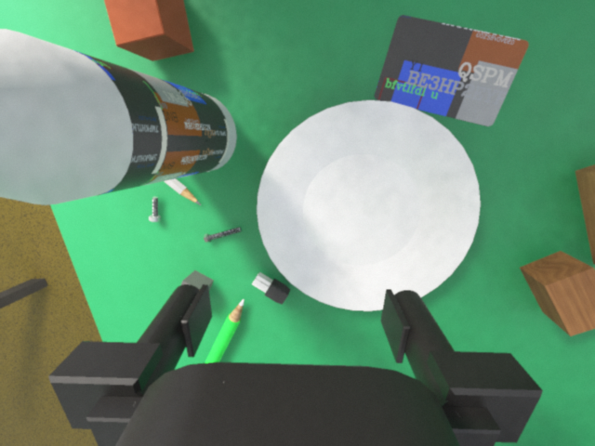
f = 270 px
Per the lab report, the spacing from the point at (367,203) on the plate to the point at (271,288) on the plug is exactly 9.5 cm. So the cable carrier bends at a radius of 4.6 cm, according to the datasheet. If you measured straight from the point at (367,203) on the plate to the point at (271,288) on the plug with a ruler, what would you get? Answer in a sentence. That's given as 9.5 cm.
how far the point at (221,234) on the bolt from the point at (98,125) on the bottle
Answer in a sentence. It comes to 13.1 cm.
